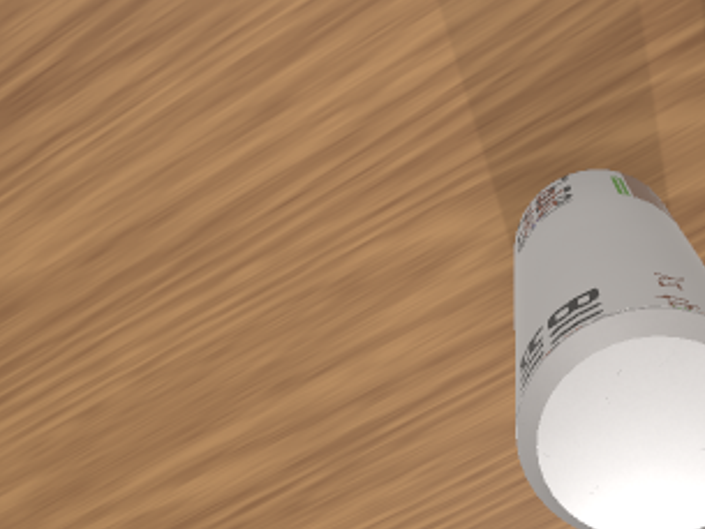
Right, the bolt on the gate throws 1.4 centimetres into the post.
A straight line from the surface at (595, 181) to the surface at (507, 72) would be 4.5 centimetres long.
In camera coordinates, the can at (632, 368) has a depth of 15.6 centimetres.
